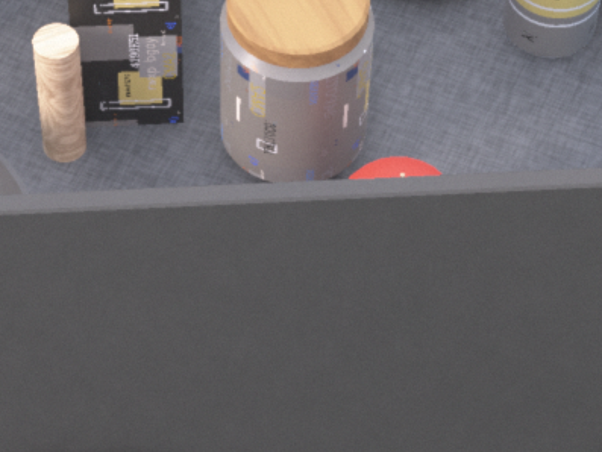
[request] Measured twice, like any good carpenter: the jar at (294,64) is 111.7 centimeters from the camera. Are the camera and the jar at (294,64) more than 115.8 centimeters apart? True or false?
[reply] False.
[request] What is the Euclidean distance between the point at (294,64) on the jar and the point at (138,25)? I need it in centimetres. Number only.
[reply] 8.3
